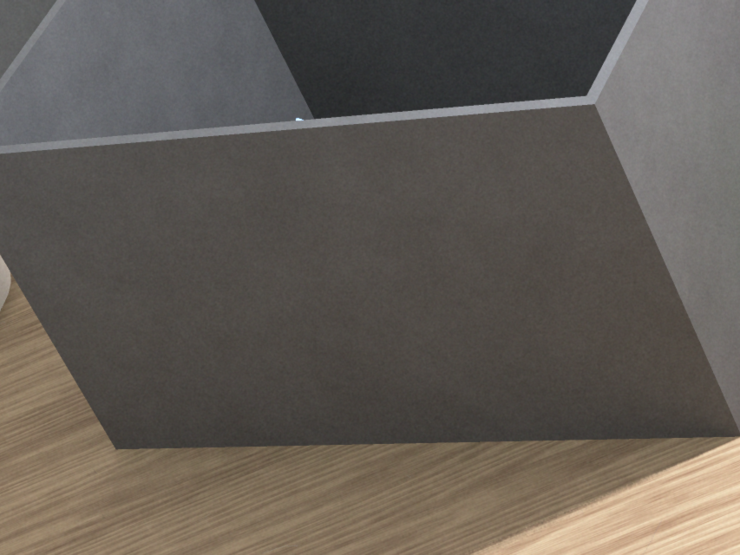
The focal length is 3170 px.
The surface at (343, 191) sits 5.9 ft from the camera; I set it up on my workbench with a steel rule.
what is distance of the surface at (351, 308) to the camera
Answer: The camera is 6.1 ft from the surface at (351, 308).
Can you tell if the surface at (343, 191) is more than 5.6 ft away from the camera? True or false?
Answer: True
